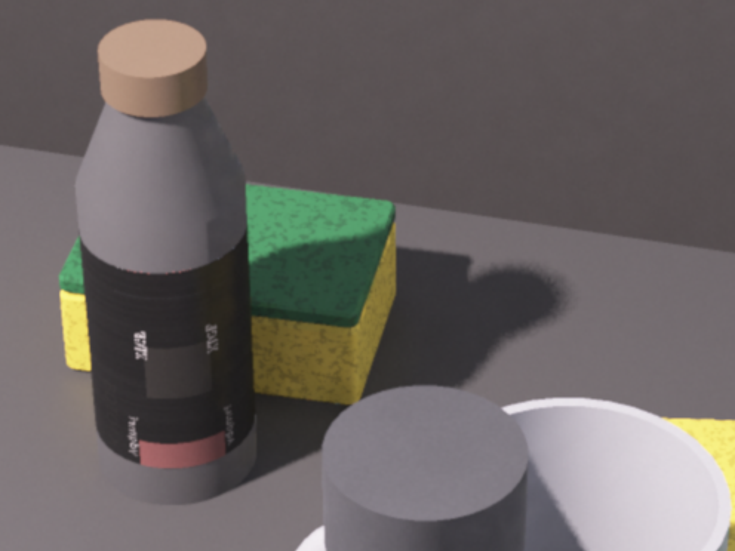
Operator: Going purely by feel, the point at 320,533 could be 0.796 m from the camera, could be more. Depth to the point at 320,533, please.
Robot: about 0.712 m
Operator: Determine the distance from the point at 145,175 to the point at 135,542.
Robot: about 0.121 m
